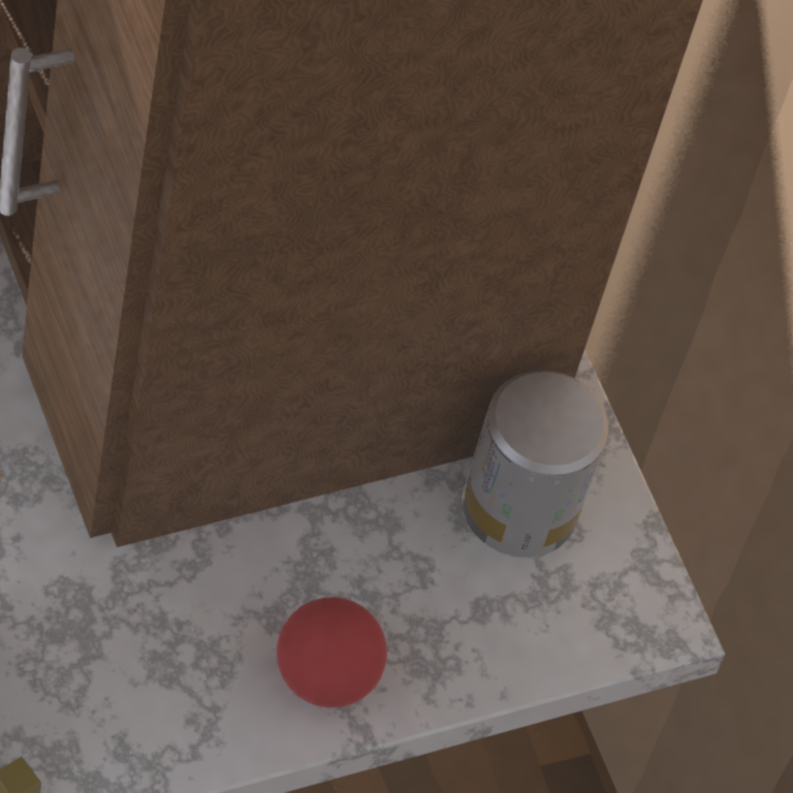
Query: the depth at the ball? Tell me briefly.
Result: Around 2.18 m.
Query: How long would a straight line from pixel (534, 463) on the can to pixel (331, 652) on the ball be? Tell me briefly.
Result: Close to 0.17 m.
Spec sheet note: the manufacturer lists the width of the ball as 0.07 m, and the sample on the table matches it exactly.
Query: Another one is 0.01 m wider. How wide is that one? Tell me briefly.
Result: Going by the figure you gave, it's 0.08 m.
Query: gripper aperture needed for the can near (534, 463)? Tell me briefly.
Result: 0.08 m wide.
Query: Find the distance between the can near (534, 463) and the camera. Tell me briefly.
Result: It's 2.35 m away.
